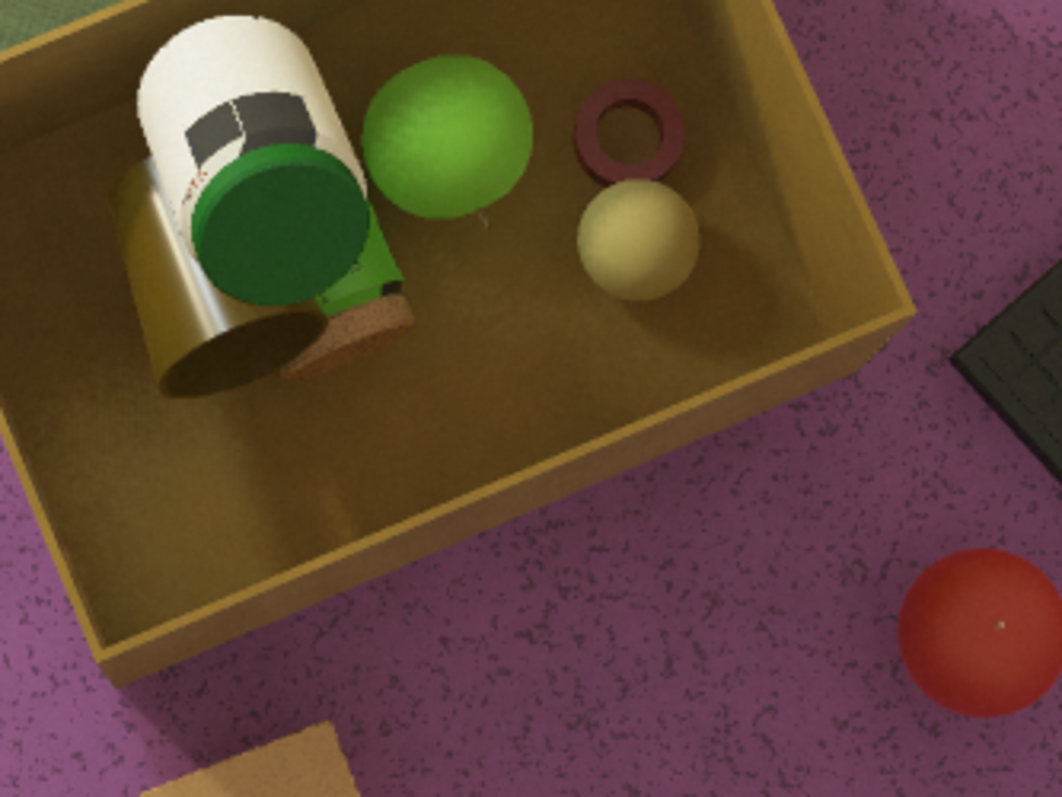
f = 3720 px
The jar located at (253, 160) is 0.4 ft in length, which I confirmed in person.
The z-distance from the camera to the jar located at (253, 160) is 4.7 ft.
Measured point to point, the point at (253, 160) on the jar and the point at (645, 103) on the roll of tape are 0.9 ft apart.
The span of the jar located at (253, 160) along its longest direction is 0.4 ft.
